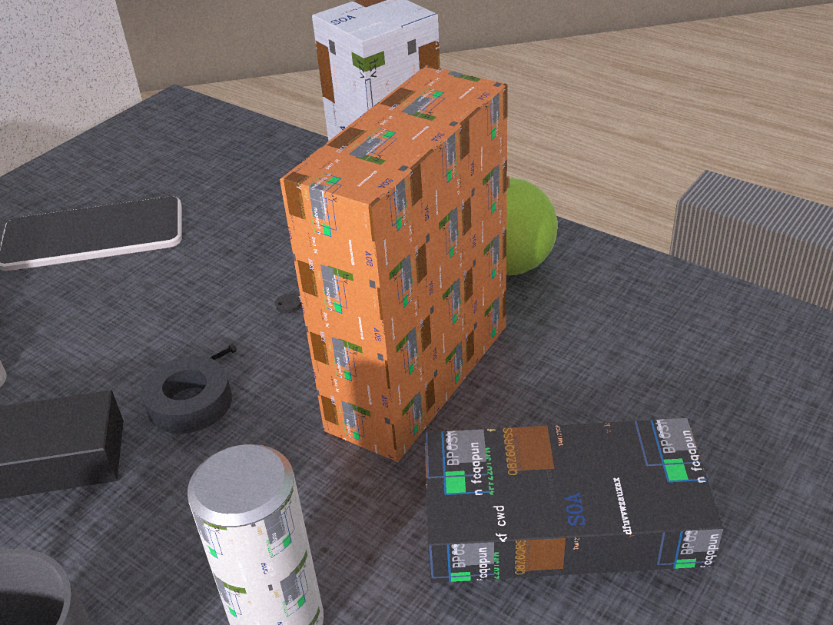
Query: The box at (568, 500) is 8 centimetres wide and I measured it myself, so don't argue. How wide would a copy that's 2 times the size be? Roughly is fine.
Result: Going by the figure you gave, it's 16 centimetres.
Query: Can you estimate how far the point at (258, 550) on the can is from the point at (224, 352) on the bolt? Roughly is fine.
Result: Straight line: 24 centimetres.
